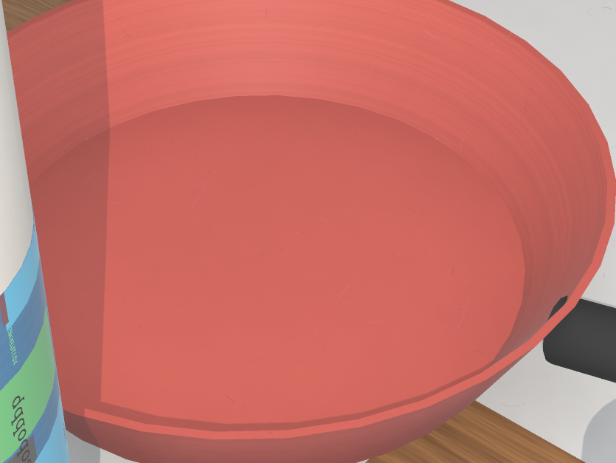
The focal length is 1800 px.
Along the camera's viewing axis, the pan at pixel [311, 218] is 64.1cm out.
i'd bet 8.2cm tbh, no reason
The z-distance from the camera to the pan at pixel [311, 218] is 64.1cm.
